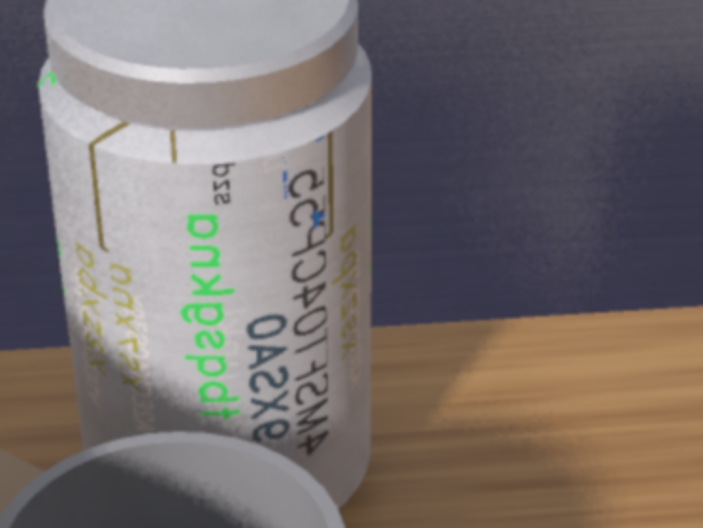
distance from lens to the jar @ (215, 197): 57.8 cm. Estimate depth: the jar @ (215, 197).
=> I'll go with the given 57.8 cm.
